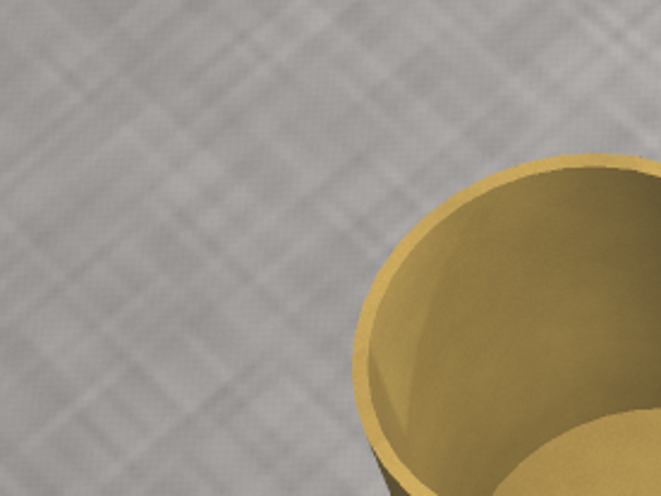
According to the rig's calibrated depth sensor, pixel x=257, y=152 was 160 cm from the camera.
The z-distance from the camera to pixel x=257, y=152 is 160 cm.
